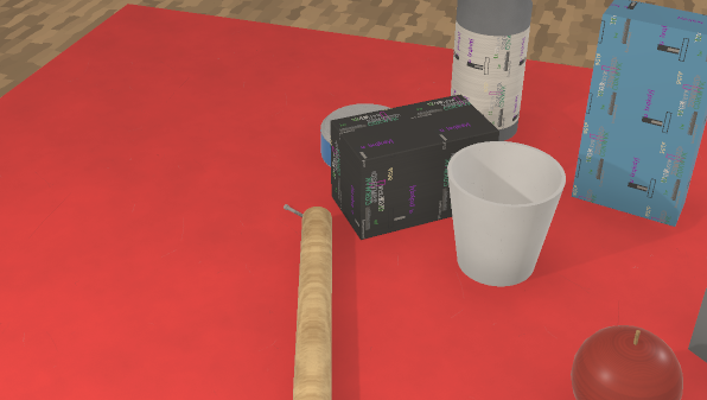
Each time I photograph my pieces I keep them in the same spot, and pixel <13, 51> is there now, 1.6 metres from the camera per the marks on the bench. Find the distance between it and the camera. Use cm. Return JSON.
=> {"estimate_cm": 160}
